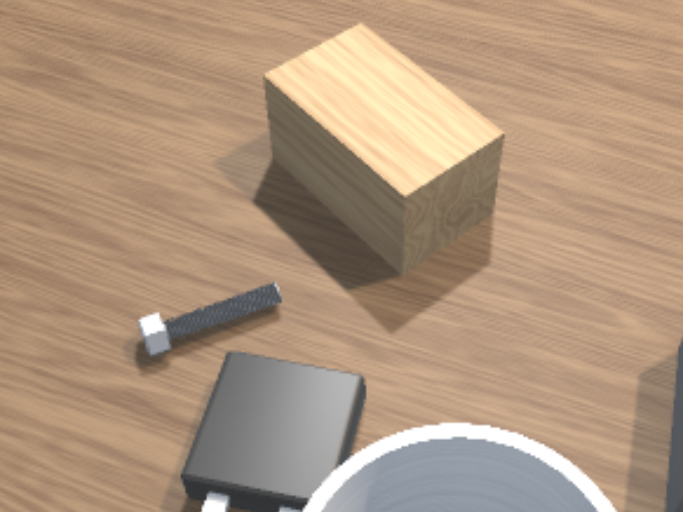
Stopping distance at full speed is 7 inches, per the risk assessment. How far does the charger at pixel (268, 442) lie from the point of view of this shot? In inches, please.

12.1 inches

